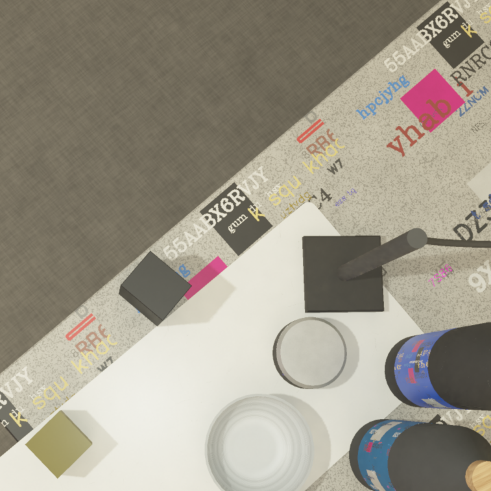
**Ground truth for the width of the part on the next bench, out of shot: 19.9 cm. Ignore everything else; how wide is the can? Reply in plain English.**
Maybe 8.8 cm.

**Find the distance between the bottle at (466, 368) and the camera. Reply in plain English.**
The depth is 92.6 cm.

